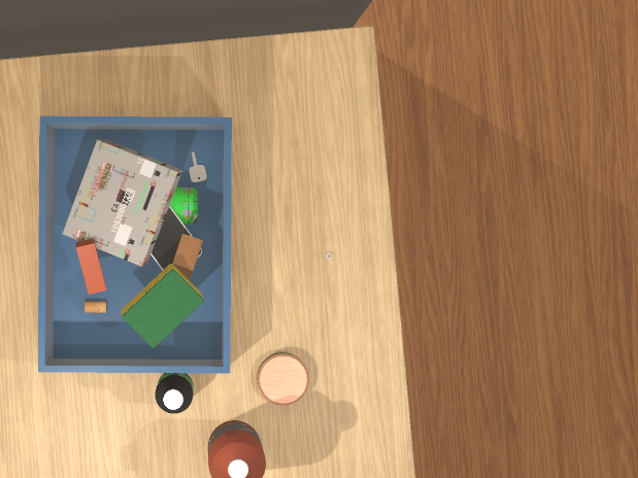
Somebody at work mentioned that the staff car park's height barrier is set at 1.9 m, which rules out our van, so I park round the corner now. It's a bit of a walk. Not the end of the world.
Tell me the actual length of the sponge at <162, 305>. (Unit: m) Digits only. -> 0.12
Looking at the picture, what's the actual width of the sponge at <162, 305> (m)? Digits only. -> 0.08
